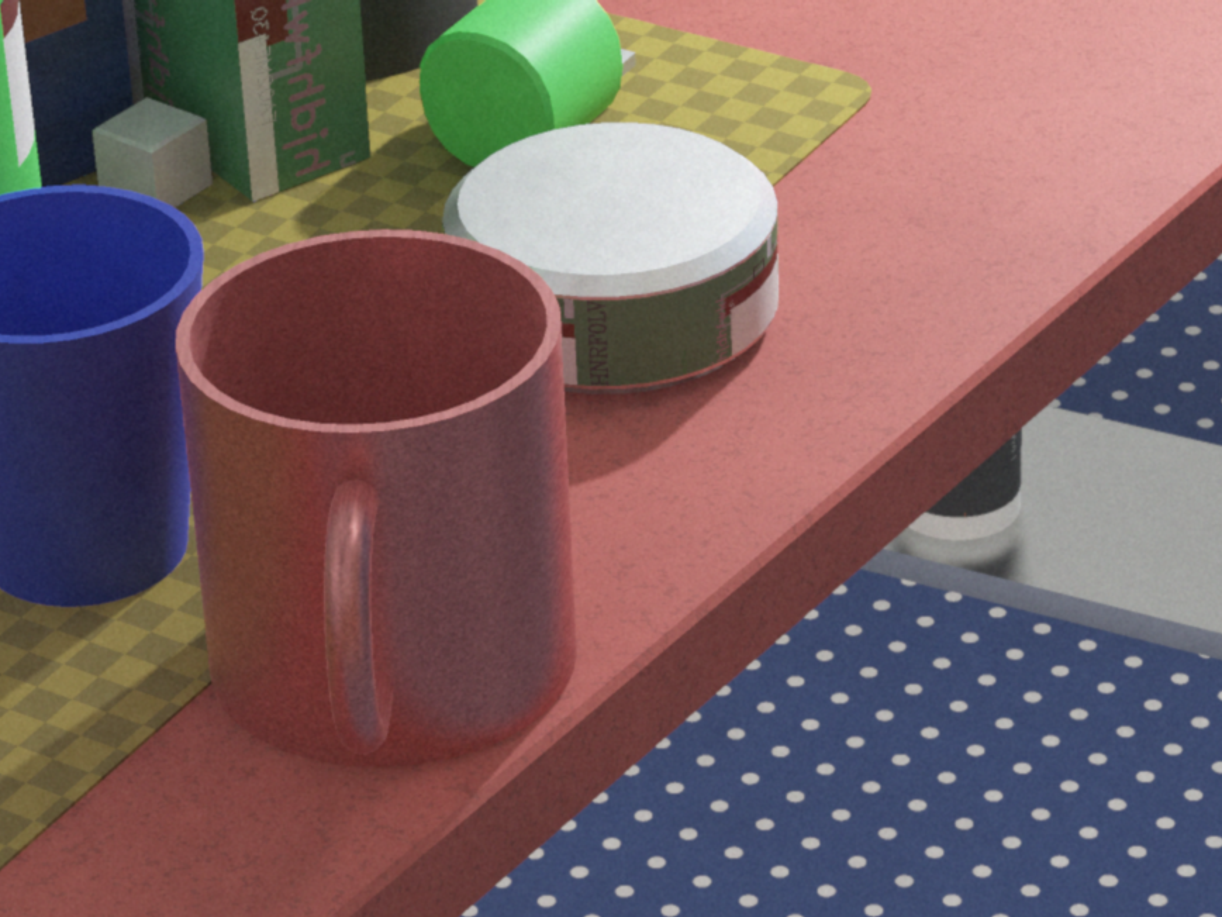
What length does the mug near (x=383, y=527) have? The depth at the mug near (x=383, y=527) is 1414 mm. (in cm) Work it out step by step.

Depth = 141.4 cm (given)
Edges: (363, 232), (391, 765)
Size in pixels = sqrt((391 - 363)**2 + (765 - 232)**2) = 534 px
Focal length ~ 4560 px
Real size = depth * size in pixels / focal length = 141.4 * 534 / 4560 = 16.6 cm
